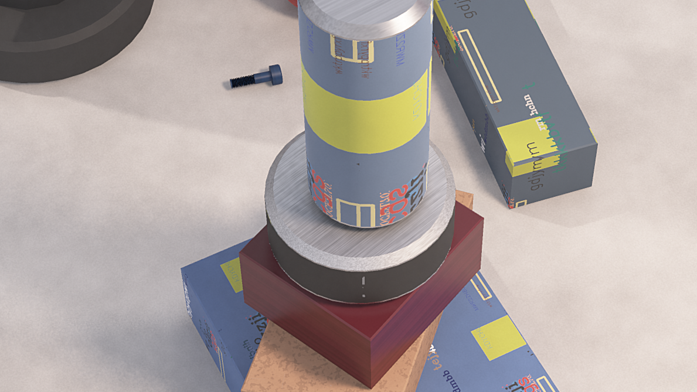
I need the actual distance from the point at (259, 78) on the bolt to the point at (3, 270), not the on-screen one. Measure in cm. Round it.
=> 18 cm
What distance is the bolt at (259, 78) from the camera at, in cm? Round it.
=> 108 cm
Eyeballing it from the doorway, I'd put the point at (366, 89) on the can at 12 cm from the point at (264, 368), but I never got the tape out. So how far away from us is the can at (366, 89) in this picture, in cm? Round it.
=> 76 cm
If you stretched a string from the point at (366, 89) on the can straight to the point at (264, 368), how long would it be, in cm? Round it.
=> 19 cm
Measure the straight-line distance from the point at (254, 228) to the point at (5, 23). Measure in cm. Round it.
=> 18 cm
